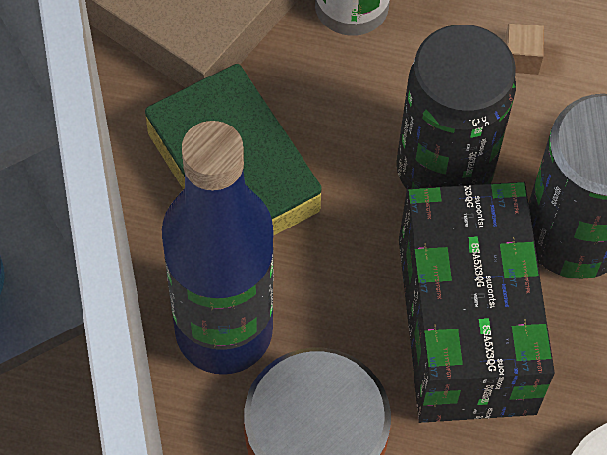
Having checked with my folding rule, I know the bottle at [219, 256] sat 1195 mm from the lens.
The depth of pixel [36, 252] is 1404 mm.
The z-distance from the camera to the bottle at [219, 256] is 1195 mm.
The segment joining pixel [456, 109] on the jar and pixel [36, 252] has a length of 375 mm.
